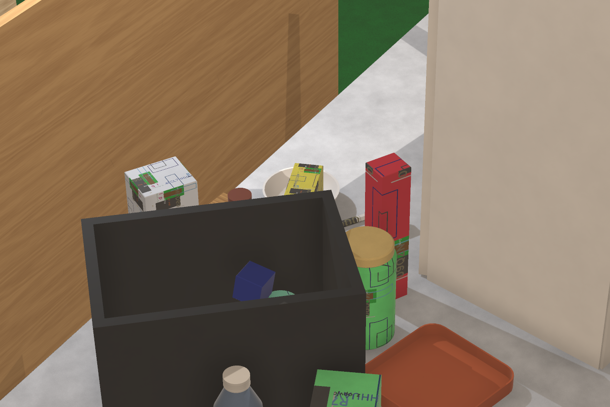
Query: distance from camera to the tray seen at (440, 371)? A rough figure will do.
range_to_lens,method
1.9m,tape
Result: 1.9m
